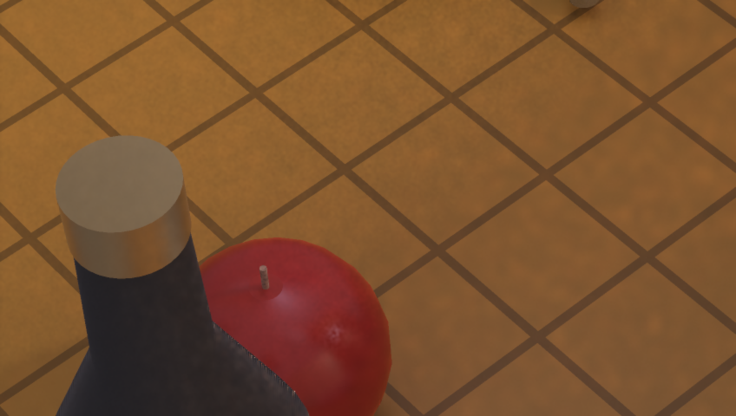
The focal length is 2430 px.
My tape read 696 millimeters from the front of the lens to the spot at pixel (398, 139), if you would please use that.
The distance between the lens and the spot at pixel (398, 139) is 696 millimeters.
